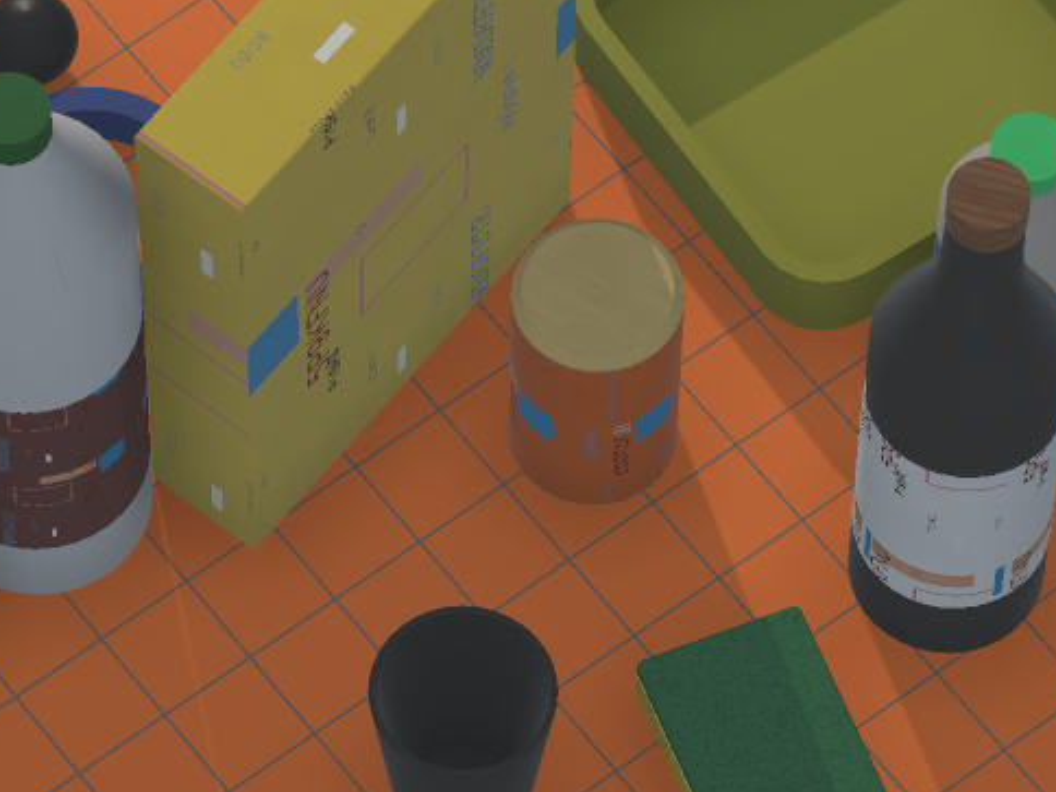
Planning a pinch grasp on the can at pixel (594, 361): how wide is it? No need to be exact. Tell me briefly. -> Approximately 6 centimetres.
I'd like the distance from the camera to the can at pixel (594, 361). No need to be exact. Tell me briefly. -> That's 344 centimetres.
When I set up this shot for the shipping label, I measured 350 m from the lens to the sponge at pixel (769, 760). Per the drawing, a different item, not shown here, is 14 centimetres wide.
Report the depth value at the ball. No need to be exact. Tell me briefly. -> Maybe 362 centimetres.
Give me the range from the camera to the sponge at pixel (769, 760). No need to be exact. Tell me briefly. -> It looks closer to 346 centimetres, so I'd double-check that 350 m.
